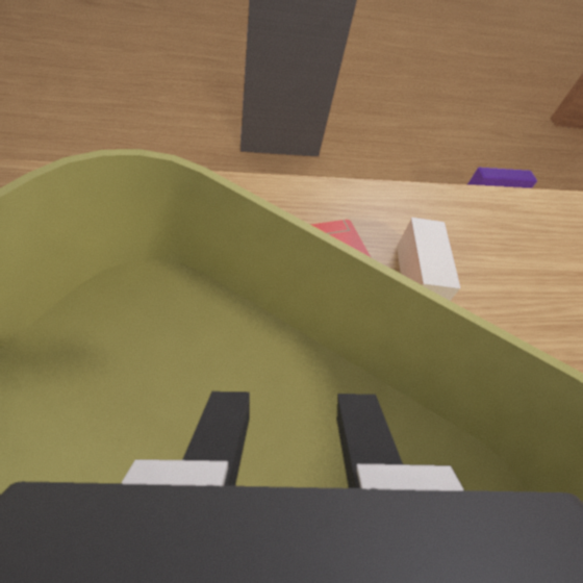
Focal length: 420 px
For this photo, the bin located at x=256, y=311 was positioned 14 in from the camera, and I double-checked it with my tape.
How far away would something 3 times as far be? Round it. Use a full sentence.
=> Going by the figure you gave, it's 42 in.
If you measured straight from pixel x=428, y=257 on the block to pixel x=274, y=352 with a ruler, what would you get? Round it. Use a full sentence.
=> The direct distance between pixel x=428, y=257 on the block and pixel x=274, y=352 works out to 6 in.
